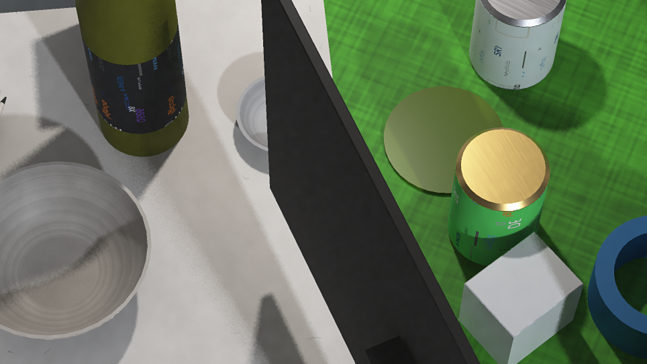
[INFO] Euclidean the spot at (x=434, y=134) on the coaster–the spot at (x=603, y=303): 8.6 inches
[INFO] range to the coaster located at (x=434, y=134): 64 inches
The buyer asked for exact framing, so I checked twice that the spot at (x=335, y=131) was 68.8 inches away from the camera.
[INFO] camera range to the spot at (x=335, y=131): 68.8 inches
